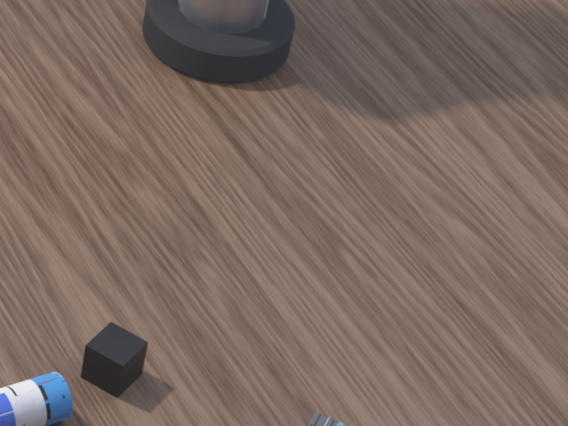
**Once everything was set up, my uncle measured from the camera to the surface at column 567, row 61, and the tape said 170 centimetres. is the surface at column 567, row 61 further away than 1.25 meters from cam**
Yes.

